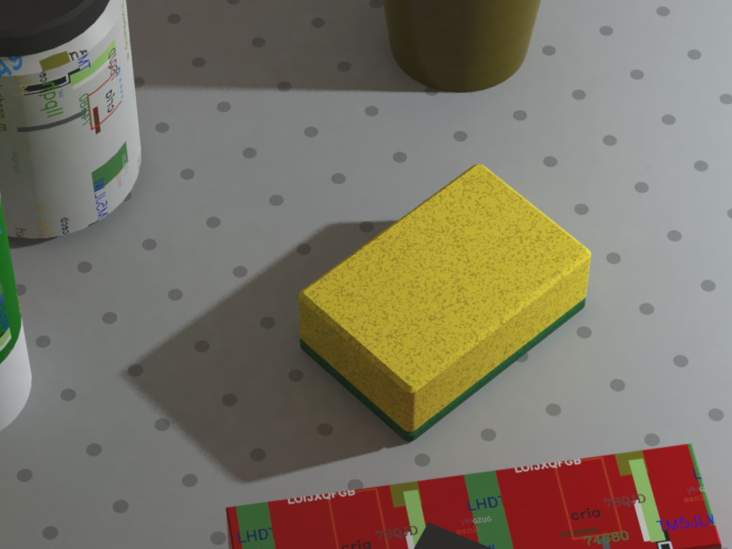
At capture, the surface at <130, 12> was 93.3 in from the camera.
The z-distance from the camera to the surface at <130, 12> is 93.3 in.
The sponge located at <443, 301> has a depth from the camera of 39.2 in.
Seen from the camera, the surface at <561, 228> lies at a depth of 40.2 in.
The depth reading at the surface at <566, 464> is 37.4 in.
